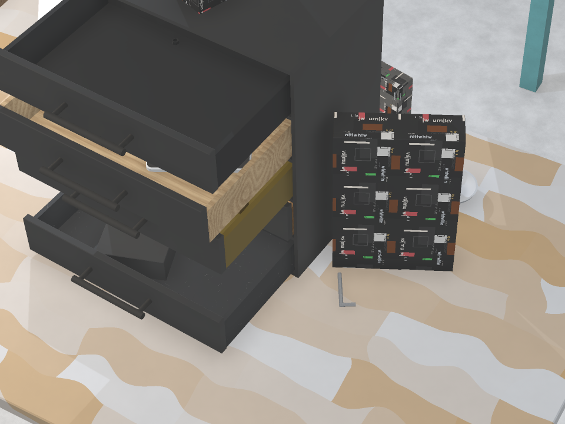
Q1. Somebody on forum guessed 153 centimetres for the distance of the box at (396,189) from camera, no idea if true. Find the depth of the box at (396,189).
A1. ~208 centimetres

